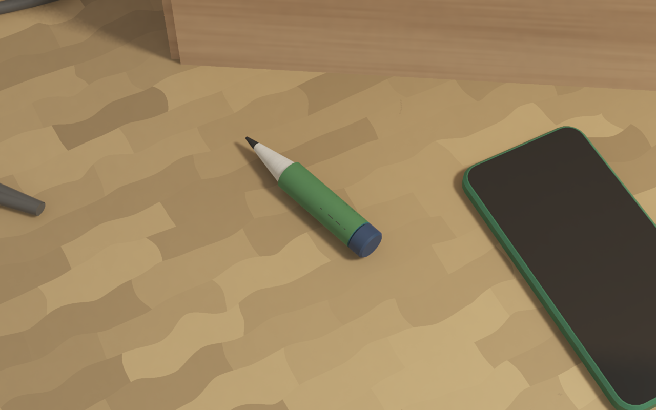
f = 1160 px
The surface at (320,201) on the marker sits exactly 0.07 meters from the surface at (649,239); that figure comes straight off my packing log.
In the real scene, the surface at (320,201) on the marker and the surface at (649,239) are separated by 0.07 meters, point to point.
